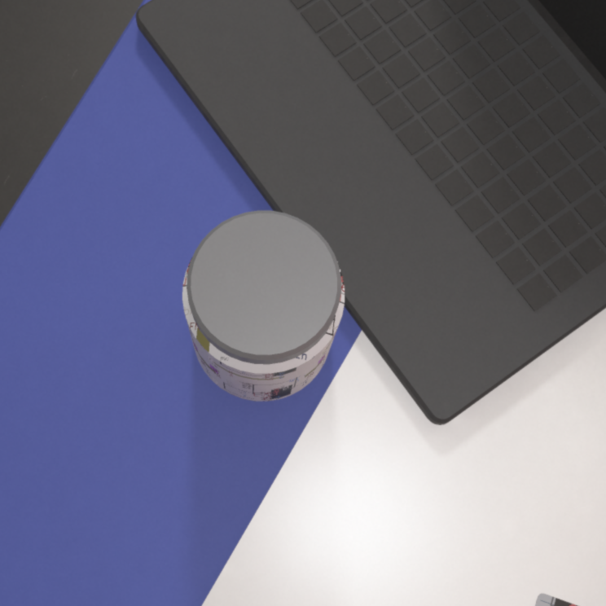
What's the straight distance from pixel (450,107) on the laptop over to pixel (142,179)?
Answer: about 18.7 cm
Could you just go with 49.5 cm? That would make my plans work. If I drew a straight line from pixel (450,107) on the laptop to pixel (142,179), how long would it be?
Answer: about 18.7 cm
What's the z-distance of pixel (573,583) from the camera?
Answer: about 57.4 cm
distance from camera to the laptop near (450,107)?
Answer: about 62.3 cm
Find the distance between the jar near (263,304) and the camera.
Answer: about 48.5 cm
